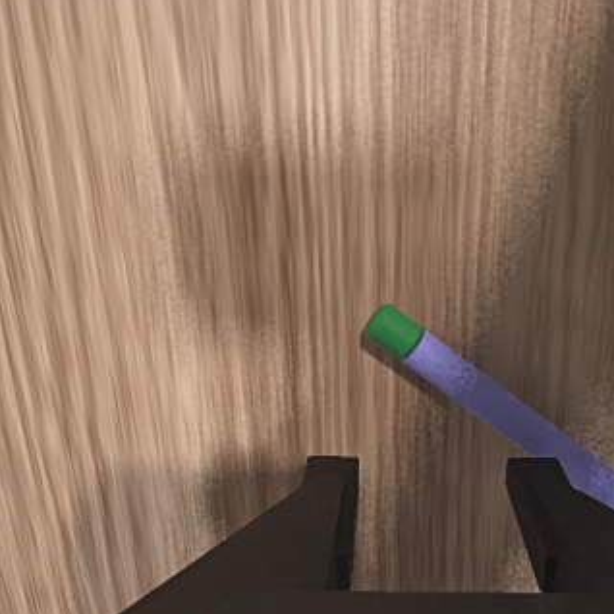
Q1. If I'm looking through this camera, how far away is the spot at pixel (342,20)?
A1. 0.106 m.

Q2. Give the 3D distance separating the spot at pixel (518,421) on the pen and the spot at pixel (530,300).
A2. 0.026 m.

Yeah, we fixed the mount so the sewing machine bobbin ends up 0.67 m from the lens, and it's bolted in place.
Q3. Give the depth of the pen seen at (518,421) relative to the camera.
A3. 0.121 m.

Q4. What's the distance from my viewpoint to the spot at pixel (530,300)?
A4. 0.119 m.

